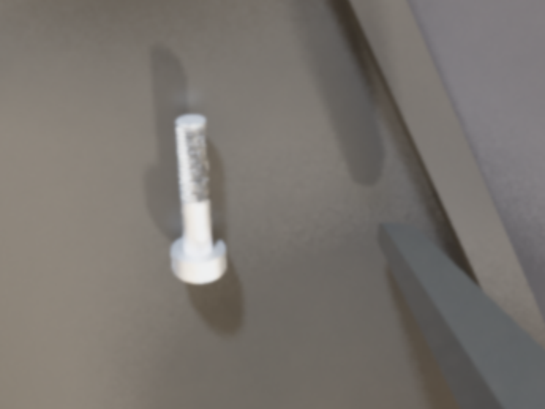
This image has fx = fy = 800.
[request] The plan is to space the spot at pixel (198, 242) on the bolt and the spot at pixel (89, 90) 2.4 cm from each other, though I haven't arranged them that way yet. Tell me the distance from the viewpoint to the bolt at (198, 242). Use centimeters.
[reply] 13.8
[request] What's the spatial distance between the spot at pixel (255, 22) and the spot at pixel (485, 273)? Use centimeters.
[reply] 5.9
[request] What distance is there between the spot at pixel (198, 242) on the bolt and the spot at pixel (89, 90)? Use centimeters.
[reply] 3.2
